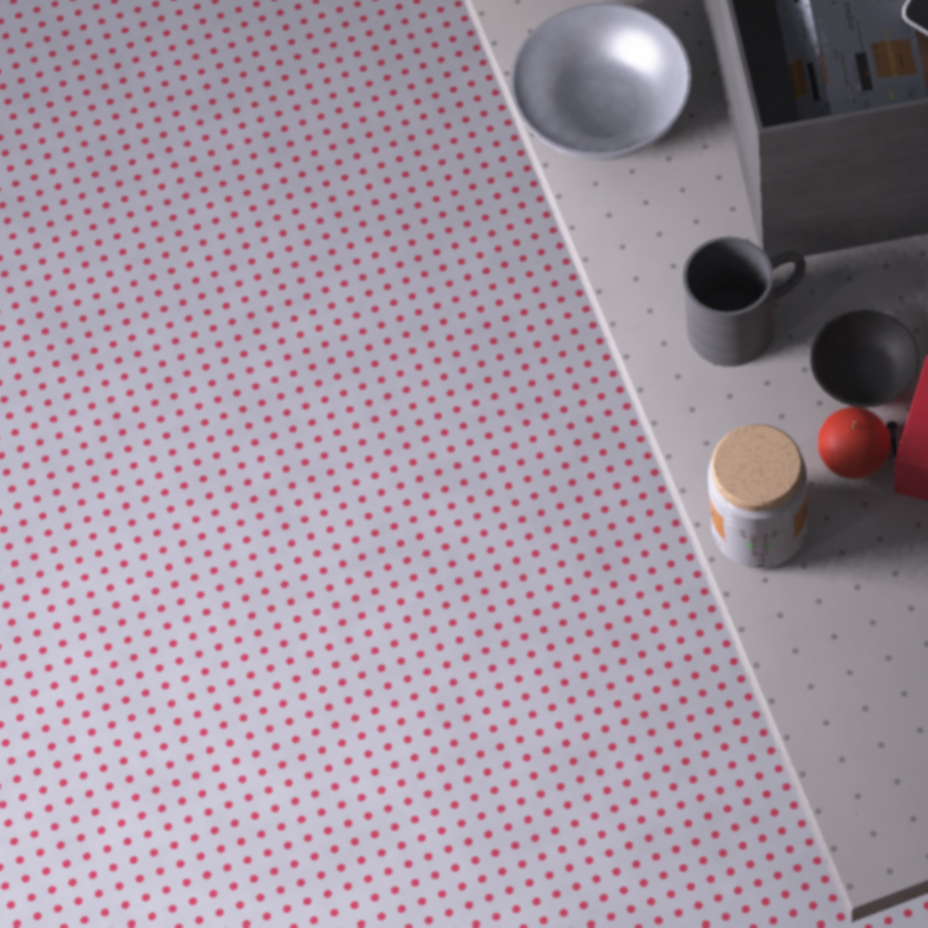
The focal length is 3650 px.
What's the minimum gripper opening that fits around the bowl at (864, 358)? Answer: 0.3 feet
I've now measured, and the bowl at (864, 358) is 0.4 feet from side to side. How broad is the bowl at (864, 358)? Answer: 0.4 feet
